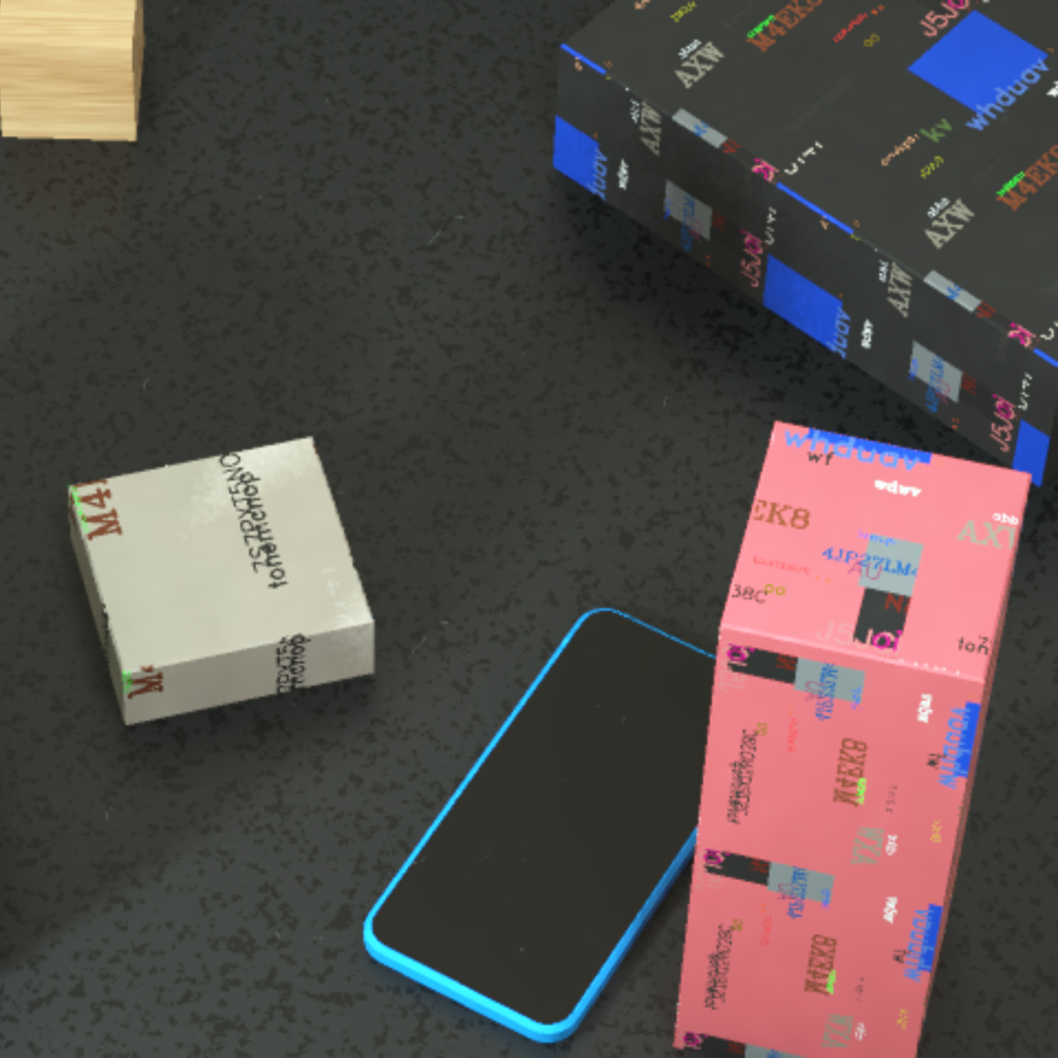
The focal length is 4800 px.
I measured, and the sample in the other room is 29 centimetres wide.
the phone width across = 7 centimetres
